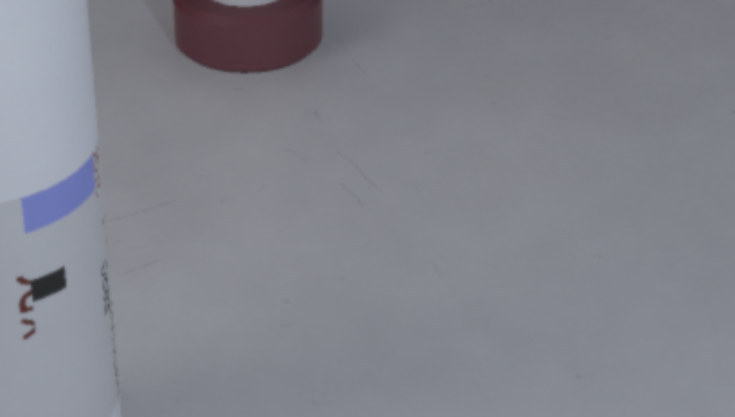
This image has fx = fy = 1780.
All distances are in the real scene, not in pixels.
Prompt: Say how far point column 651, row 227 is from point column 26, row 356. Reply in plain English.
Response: They're about 35.6 cm apart.

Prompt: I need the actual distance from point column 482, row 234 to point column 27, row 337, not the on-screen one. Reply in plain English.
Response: Close to 29.8 cm.

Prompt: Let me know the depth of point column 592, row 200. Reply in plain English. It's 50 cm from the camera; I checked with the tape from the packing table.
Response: Depth: 50 cm.

